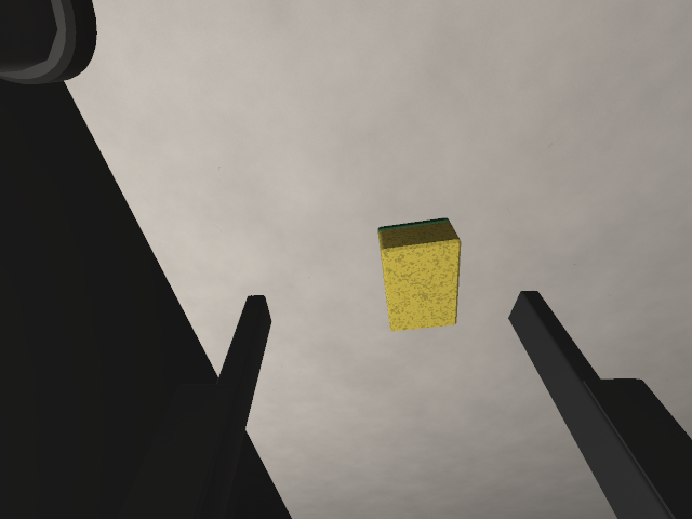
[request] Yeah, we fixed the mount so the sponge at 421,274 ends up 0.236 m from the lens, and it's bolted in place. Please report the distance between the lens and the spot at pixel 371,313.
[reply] 0.312 m
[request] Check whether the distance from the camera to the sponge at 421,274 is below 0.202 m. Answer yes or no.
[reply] no
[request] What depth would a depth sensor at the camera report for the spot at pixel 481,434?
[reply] 0.451 m
